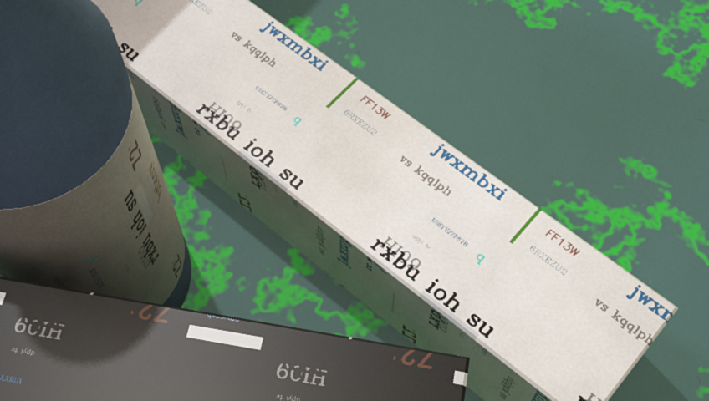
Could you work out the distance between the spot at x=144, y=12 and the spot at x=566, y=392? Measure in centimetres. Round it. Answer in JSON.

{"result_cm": 17}

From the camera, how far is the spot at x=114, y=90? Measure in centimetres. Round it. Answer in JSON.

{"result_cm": 22}

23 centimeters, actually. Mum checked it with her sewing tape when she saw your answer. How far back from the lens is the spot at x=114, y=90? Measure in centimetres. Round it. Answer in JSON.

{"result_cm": 23}

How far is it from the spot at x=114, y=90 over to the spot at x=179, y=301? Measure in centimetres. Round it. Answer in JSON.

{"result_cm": 11}

